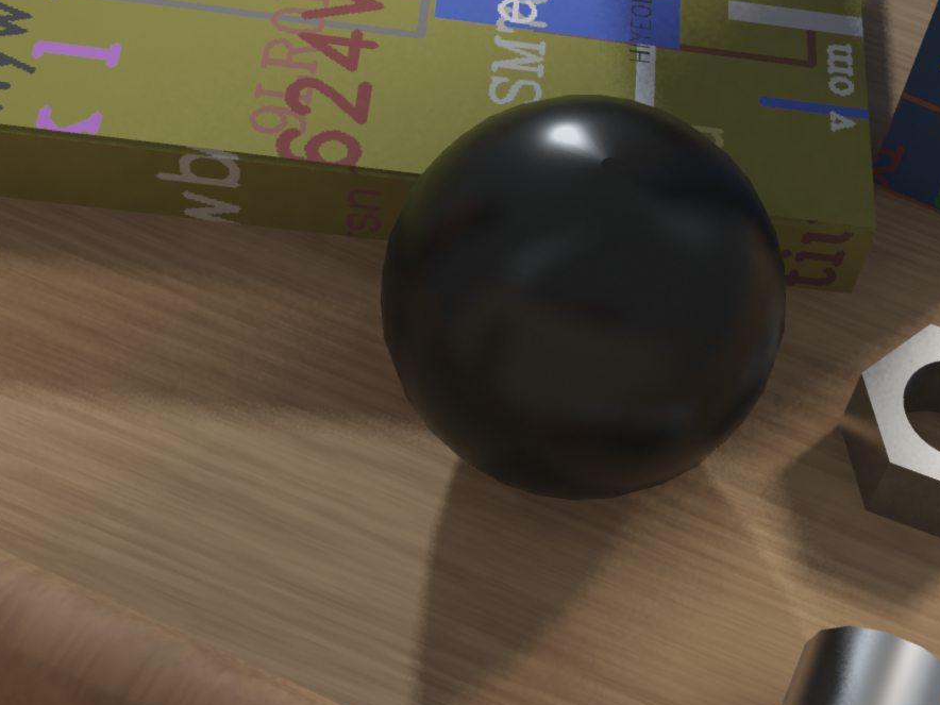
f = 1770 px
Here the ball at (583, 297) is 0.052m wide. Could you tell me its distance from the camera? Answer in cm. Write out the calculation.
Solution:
Actual span: about 5.2 cm (your figure)
Edges: (381, 297), (785, 297)
Span in the image = 785 - 381 = 404 px
Distance = focal length * actual span / span in the image = 1770 * 5.2 / 404 = 22.8 cm
